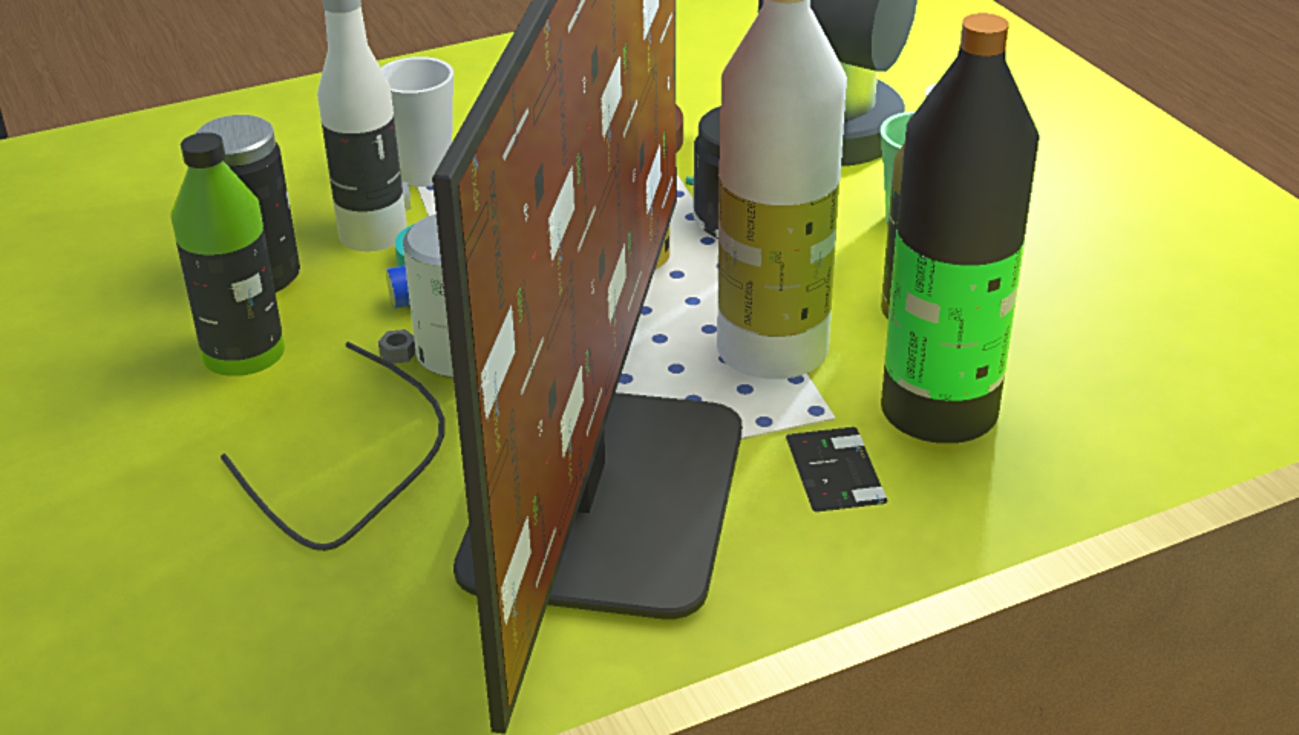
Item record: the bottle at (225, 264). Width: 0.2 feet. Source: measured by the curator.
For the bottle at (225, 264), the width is 0.2 feet.
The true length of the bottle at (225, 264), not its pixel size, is 0.6 feet.
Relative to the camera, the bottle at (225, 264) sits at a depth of 3.9 feet.
